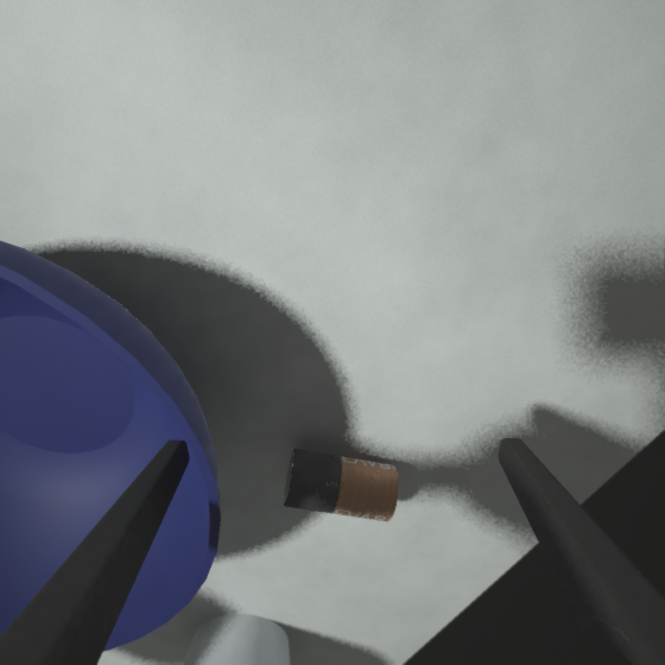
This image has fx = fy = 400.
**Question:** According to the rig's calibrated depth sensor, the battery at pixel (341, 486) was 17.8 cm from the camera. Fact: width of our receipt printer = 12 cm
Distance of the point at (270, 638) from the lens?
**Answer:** about 24.7 cm

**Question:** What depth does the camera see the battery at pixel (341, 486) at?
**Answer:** 17.8 cm

